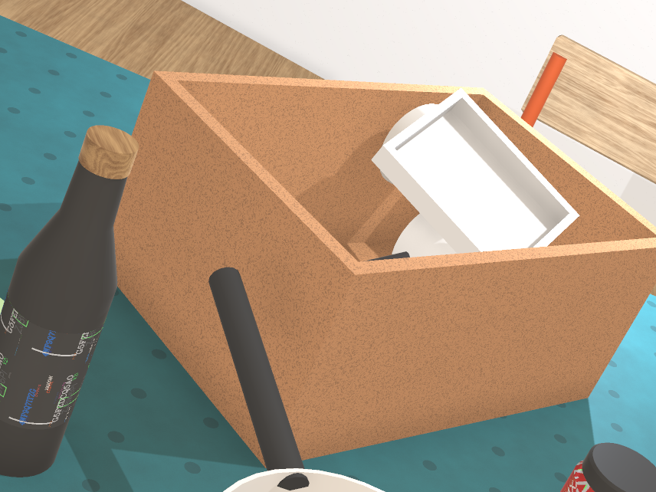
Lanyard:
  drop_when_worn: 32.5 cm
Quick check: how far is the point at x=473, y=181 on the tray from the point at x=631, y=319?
Measured point to point, the point at x=473, y=181 on the tray and the point at x=631, y=319 are 18.8 cm apart.
